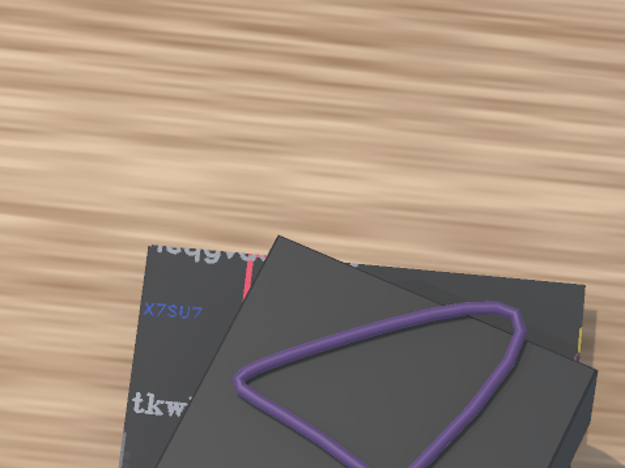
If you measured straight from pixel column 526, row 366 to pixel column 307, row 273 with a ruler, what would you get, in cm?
6.5
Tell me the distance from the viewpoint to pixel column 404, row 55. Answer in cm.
120.4
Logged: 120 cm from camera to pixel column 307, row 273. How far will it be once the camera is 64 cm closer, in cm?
56
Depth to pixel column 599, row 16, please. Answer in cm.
129.8
